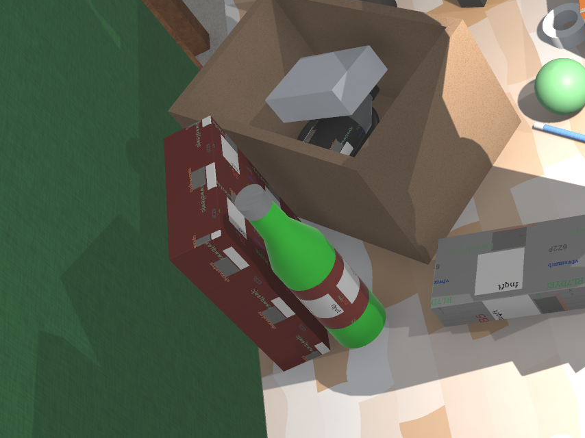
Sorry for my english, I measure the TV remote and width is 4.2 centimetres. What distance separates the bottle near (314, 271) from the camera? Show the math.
Actual span ≈ 5.8 cm
Edge pixels: (285, 284), (330, 244)
Apparent span = sqrt((330 - 285)^2 + (284 - 244)^2) = 60 px
Focal length ≈ 1190 px
Depth = focal length * actual span / apparent span = 1190 * 5.8 / 60 = 115.0 cm
